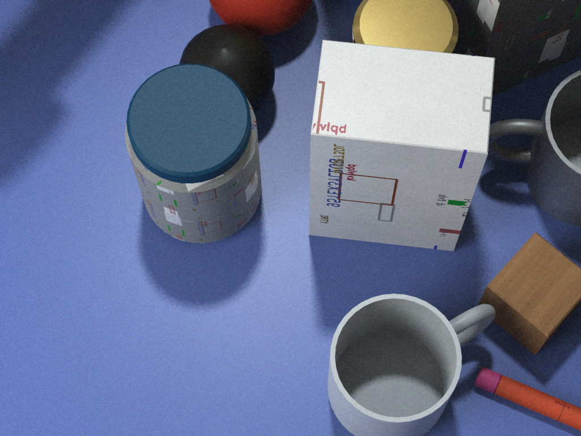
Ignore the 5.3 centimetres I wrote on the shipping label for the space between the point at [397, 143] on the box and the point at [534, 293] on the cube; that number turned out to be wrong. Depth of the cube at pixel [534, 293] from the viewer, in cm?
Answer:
approximately 81 centimetres
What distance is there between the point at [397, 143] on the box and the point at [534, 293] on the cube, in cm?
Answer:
approximately 16.2 centimetres
